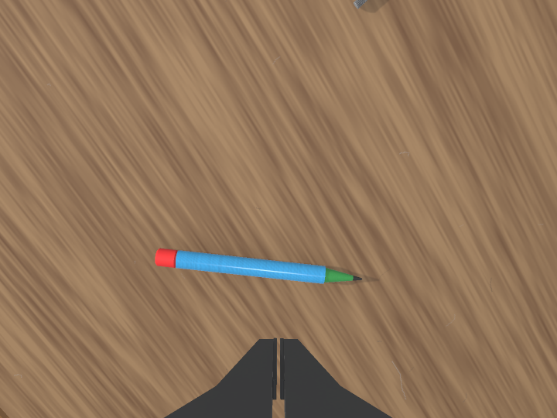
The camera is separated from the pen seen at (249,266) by 25.4 centimeters.
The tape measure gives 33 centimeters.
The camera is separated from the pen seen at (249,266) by 33 centimeters.
